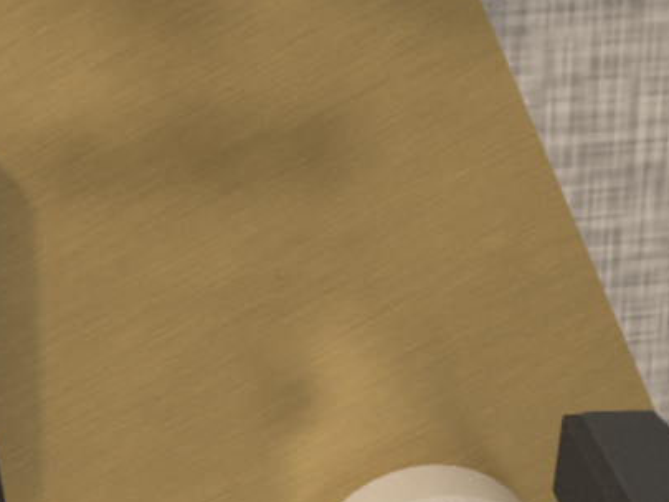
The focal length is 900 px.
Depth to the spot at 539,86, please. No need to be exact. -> ~22 centimeters.
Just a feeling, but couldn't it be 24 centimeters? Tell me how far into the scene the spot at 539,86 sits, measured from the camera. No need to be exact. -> ~22 centimeters.
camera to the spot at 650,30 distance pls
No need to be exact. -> ~22 centimeters.
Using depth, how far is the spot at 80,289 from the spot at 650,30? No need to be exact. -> ~15 centimeters.
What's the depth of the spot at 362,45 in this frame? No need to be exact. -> ~21 centimeters.
